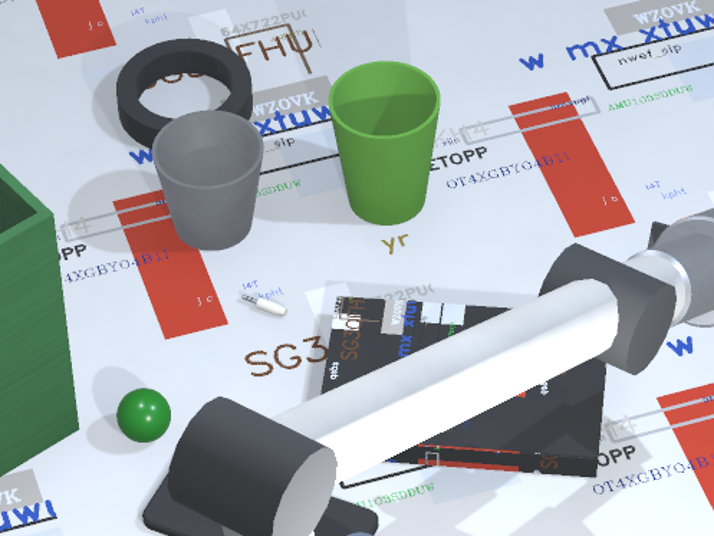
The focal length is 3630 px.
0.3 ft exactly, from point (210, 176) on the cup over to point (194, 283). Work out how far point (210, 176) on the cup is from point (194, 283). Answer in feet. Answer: 0.3 ft
